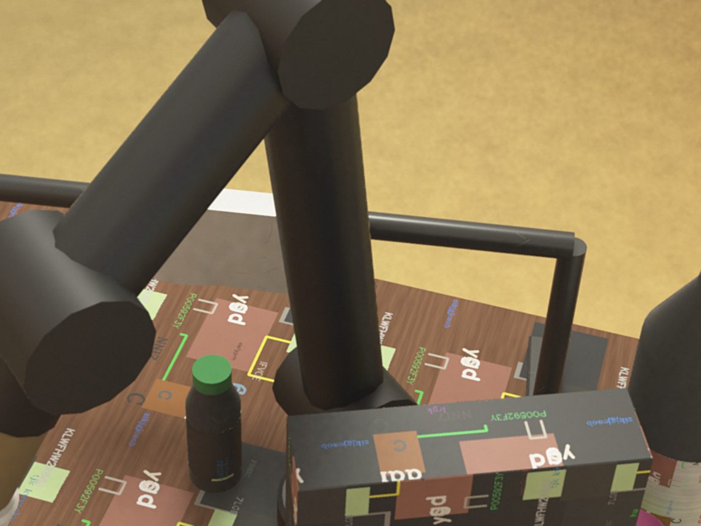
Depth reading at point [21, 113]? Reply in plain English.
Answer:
281 centimetres from the camera.
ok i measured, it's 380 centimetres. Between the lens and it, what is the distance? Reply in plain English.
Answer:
380 centimetres from the camera.
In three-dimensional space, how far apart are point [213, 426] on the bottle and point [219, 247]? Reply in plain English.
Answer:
I get 18.8 centimetres.
